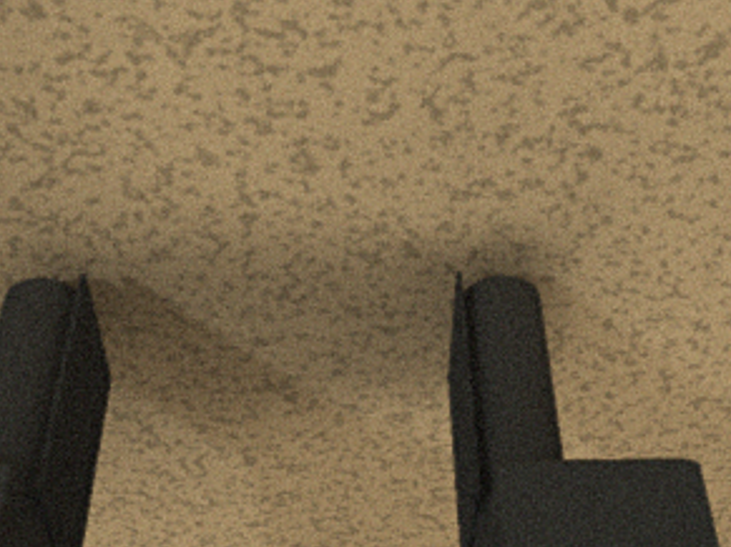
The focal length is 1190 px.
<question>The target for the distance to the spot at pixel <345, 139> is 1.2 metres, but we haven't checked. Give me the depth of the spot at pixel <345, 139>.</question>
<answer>about 0.127 metres</answer>
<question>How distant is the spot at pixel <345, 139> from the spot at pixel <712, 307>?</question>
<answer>about 0.056 metres</answer>
